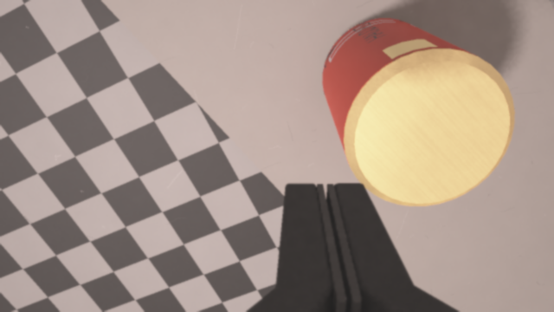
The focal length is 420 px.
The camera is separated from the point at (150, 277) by 36 cm.
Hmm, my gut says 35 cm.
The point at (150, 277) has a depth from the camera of 36 cm.
